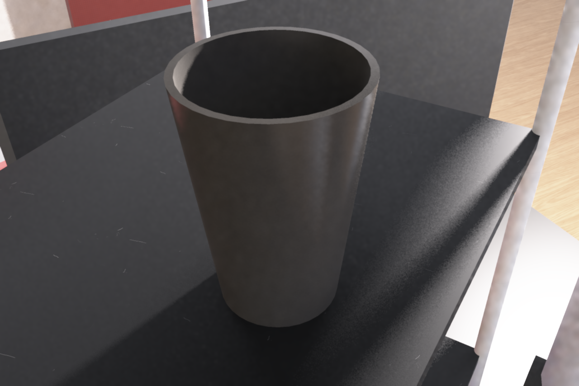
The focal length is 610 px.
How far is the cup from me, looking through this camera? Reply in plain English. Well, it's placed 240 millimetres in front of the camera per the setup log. It's 240 millimetres, as stated.
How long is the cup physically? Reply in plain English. It's 143 millimetres long.
